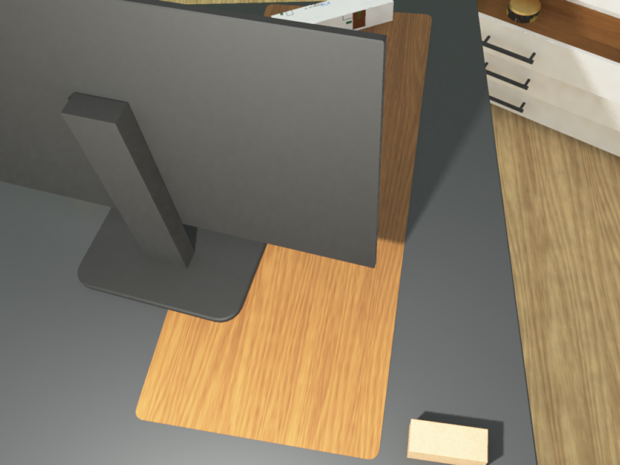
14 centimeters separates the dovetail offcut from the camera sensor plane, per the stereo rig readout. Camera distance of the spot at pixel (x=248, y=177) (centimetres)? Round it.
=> 61 centimeters.
